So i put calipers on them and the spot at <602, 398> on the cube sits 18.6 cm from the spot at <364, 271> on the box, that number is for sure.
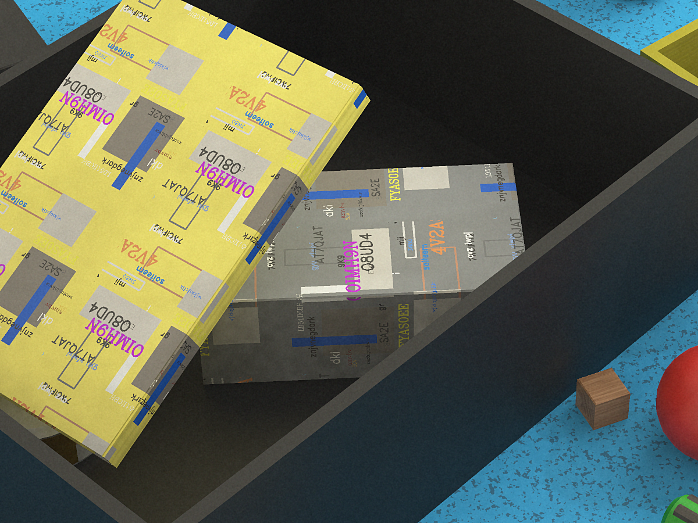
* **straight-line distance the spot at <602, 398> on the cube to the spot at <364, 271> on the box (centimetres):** 18.6
